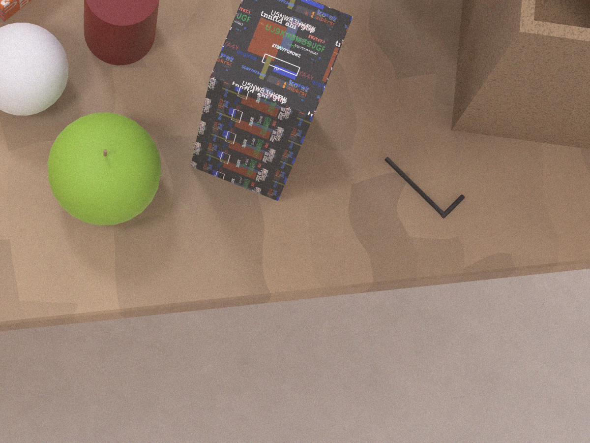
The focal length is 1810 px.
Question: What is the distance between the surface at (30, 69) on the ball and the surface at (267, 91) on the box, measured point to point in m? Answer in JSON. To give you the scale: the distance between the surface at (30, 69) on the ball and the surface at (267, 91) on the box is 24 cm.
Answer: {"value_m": 0.24}

